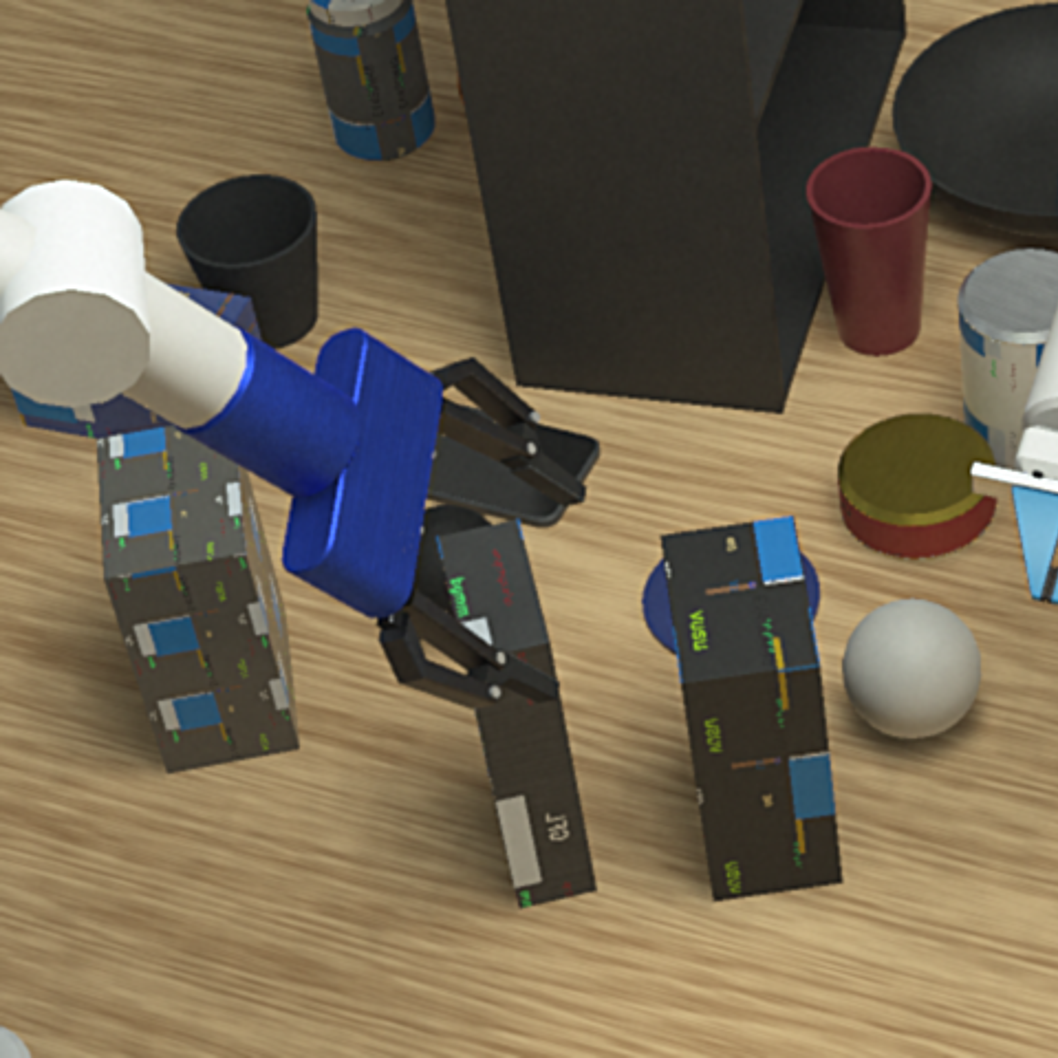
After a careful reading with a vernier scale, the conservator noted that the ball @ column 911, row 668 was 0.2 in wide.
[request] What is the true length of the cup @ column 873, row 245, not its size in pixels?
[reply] Maybe 0.4 ft.
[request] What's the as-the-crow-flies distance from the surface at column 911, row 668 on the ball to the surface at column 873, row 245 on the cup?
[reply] The distance is about 0.9 ft.
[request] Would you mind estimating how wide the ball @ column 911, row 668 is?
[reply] 0.2 in can't be right. It looks like about 0.2 ft.
